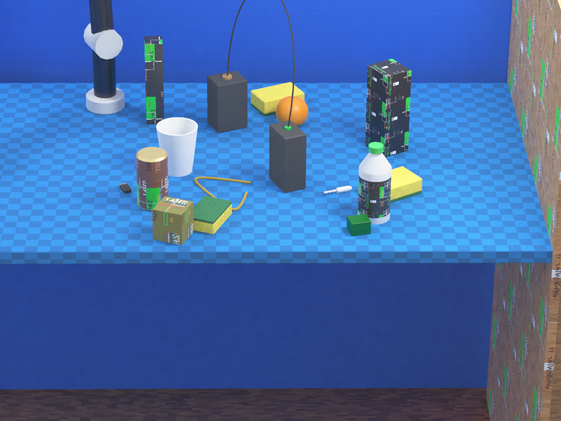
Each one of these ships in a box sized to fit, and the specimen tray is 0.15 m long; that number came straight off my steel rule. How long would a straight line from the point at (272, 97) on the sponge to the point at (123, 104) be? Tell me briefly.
About 0.35 m apart.

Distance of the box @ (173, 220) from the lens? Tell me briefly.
4.25 m, roughly.

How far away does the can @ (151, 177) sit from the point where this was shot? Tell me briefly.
Somewhere near 4.35 m.

